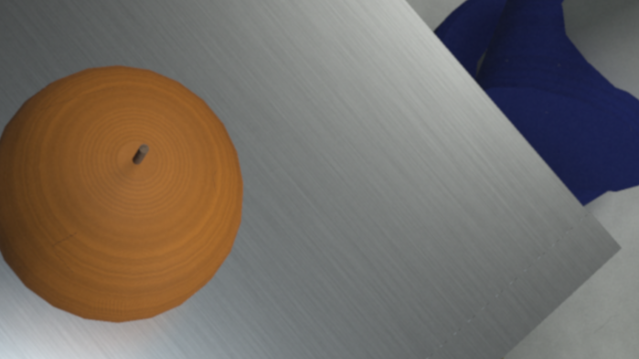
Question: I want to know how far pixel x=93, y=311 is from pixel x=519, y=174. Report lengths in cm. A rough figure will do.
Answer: 16 centimeters

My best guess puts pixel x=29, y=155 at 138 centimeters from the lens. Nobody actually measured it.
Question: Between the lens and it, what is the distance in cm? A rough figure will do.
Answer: 45 centimeters

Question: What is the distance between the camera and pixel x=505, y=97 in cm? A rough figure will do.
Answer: 80 centimeters

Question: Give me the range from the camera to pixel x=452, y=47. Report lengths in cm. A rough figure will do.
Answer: 89 centimeters

